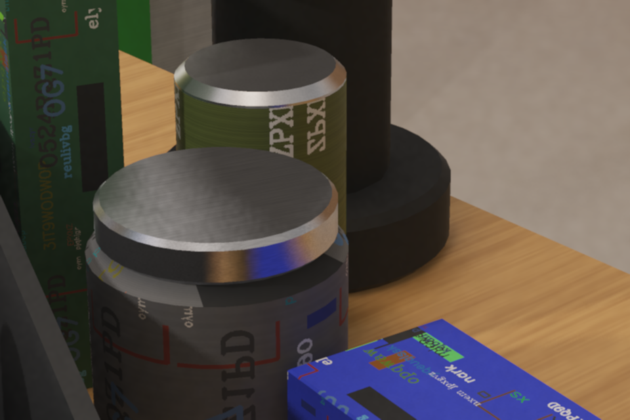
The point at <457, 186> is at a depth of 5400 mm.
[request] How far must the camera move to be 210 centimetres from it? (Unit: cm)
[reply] 330
